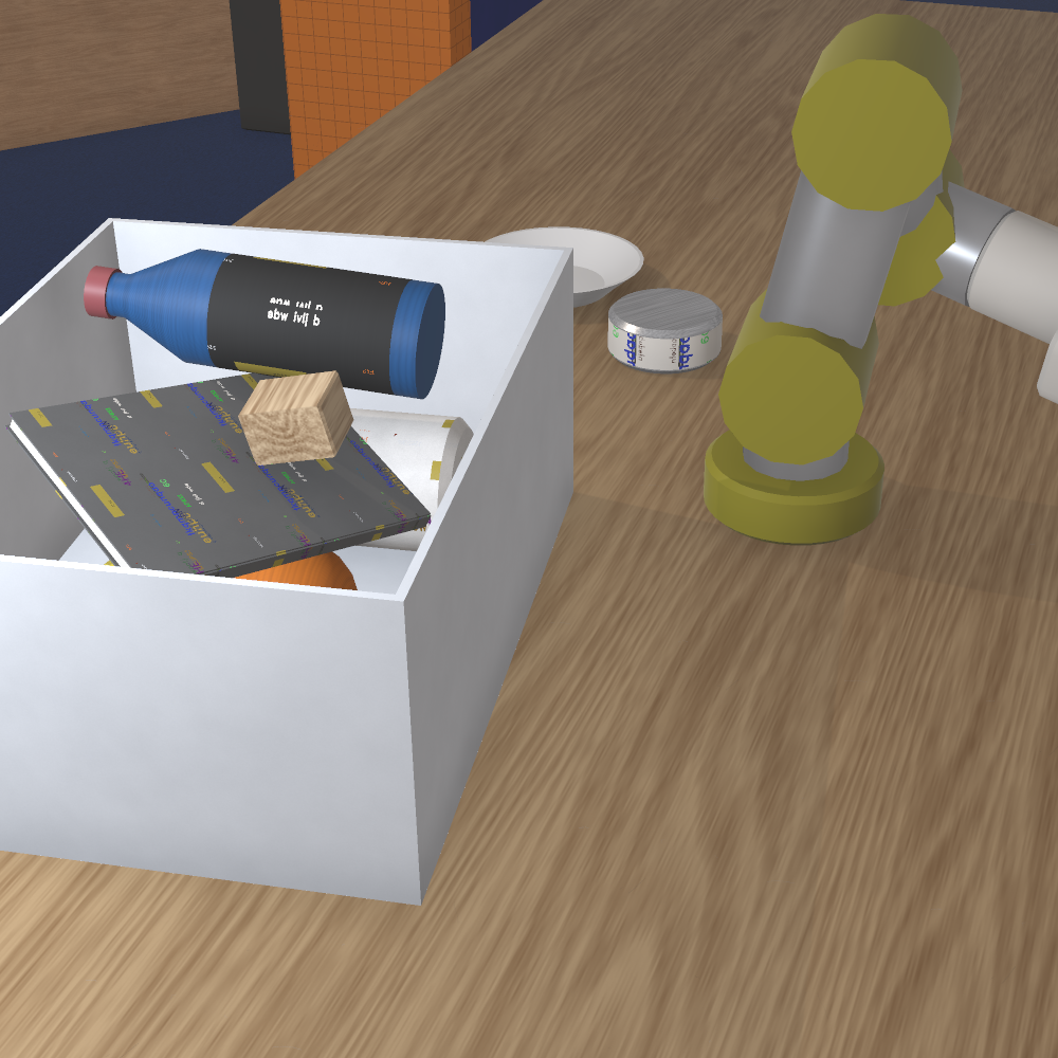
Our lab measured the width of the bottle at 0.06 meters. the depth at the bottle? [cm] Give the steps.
Actual size = 6.0 cm, as given
Endpoints: (254, 373), (272, 259)
Size in the image = √((272 - 254)² + (373 - 259)²) = 115 px
Focal length ≈ 1820 px
Distance from the camera = focal length × actual size / size in the image = 1820 × 6.0 / 115 = 95.0 cm
